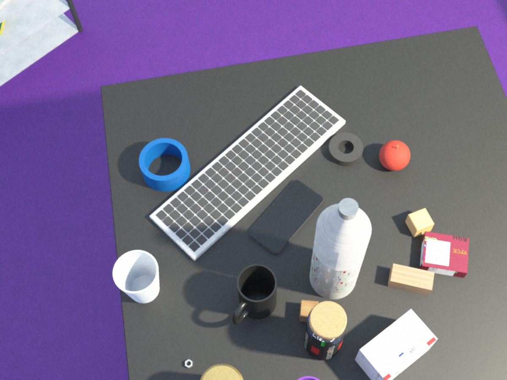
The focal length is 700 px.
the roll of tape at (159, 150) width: 0.1 meters
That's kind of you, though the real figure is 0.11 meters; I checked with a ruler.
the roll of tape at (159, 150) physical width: 0.11 meters
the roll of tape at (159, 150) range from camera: 1.65 meters
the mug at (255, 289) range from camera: 1.51 meters
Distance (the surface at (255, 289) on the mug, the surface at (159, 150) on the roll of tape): 0.41 meters
